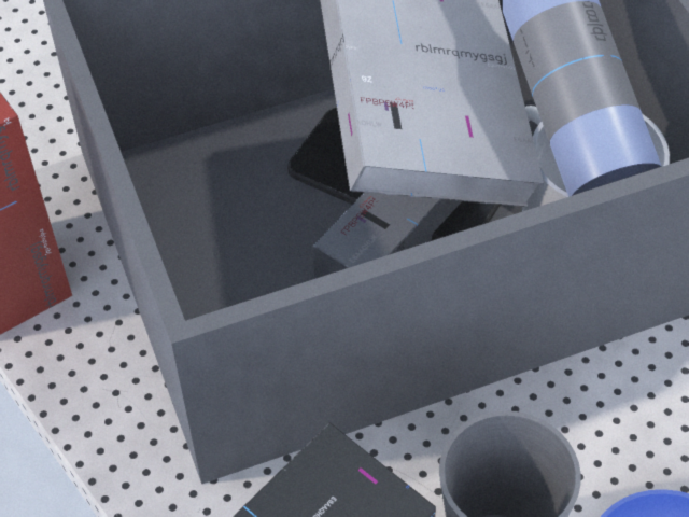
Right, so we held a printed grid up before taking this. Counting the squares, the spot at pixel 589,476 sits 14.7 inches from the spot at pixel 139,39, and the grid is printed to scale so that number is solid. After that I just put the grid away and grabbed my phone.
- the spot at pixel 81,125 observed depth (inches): 33.8
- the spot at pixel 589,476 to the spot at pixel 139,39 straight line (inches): 14.7
